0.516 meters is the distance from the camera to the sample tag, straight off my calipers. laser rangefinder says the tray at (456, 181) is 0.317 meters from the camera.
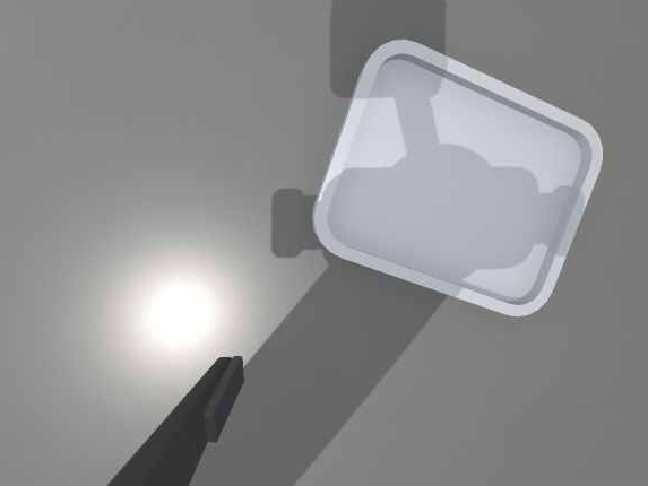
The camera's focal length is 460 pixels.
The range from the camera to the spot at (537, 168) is 0.323 meters.
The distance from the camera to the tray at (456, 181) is 0.317 meters.
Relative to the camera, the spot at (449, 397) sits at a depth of 0.335 meters.
